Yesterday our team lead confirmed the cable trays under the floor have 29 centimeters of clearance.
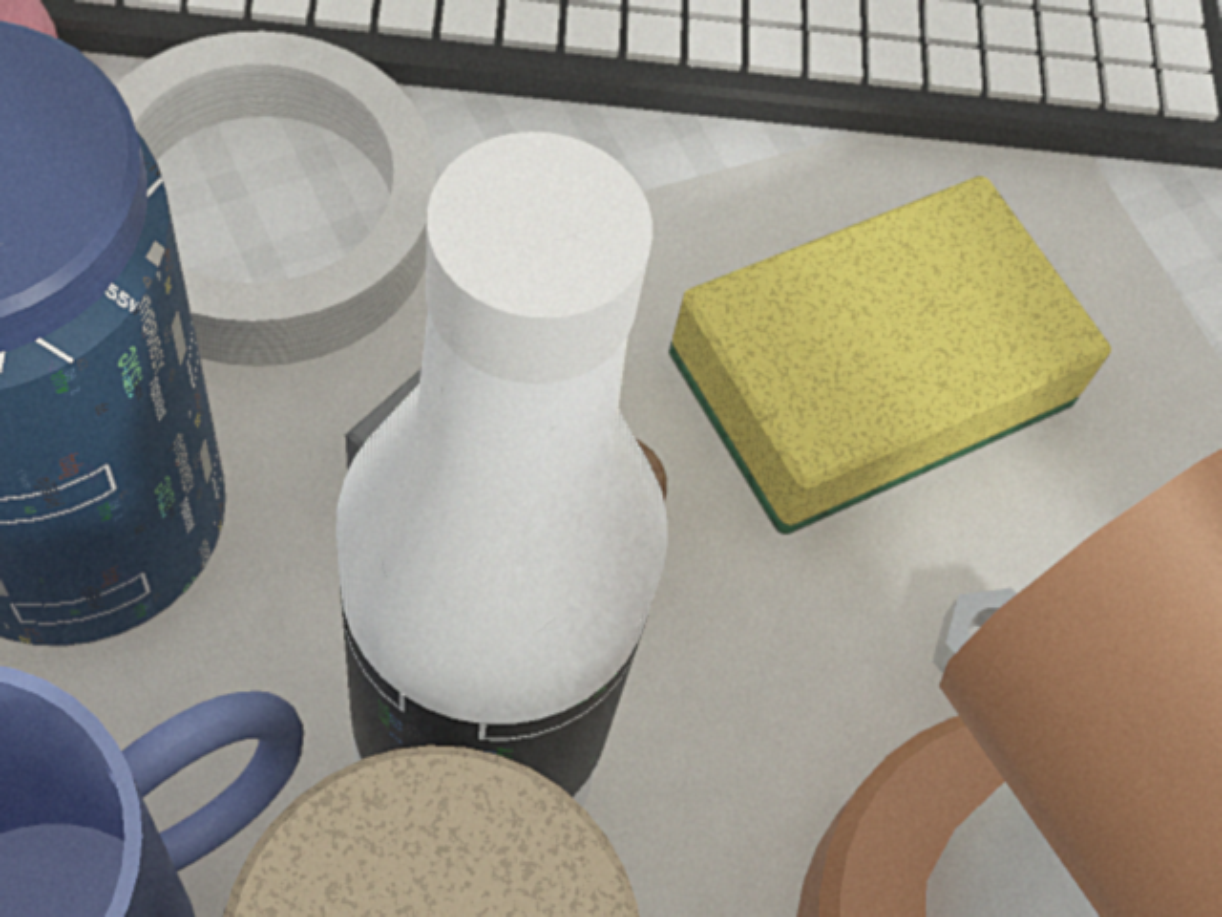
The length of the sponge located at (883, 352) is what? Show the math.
Distance ≈ 47.7 cm
Opposite edges: (712, 423), (1054, 269)
Size in pixels = sqrt((1054 - 712)^2 + (423 - 269)^2) = 375 px
Focal length ≈ 1700 px
Real size = distance * size in pixels / focal length = 47.7 * 375 / 1700 = 10.5 cm
